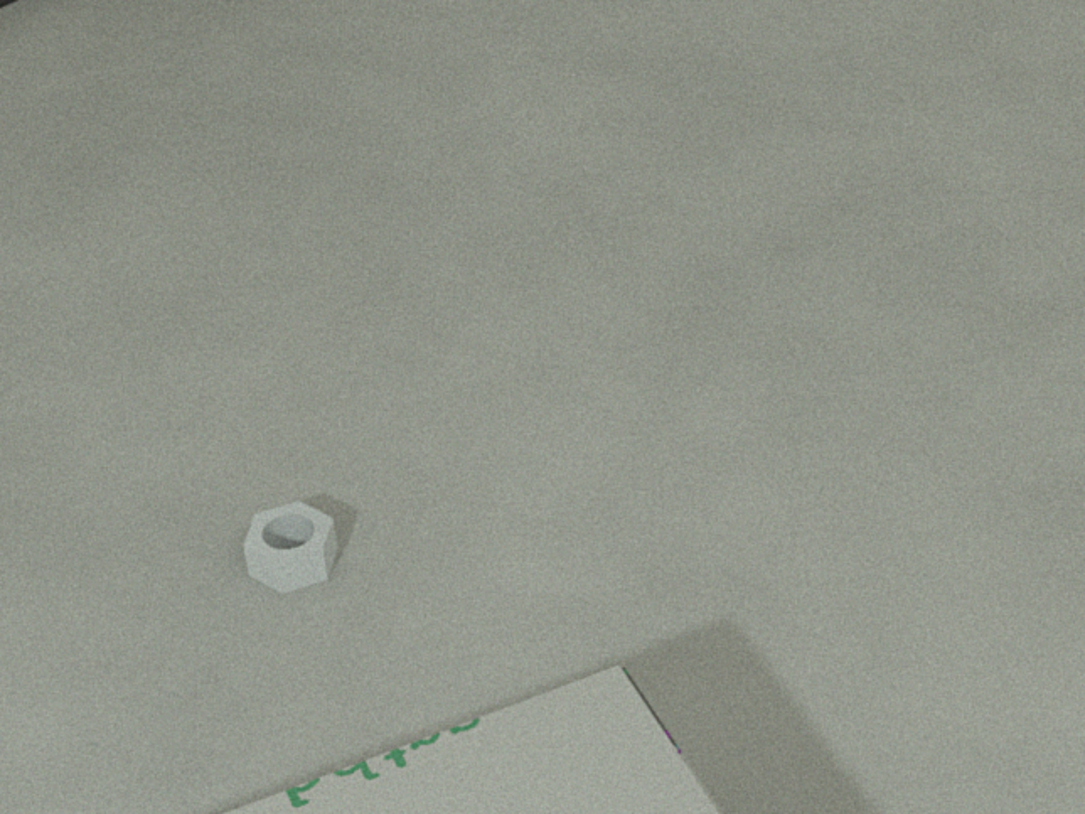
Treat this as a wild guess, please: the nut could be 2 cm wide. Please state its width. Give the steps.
Distance ≈ 42.1 cm
Endpoints: (247, 560), (334, 534)
Apparent size = √((334 - 247)² + (560 - 534)²) = 91 px
Focal length ≈ 2120 px
True size = distance × apparent size / focal length = 42.1 × 91 / 2120 = 1.8 cm
